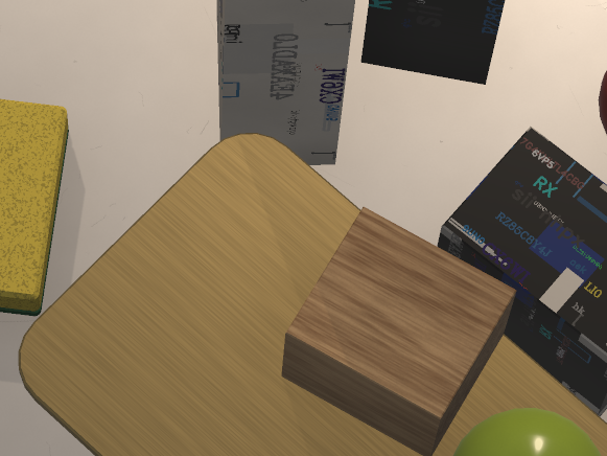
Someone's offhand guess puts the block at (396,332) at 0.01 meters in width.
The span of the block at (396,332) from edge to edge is 0.08 meters.
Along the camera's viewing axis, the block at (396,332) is 1.22 meters out.
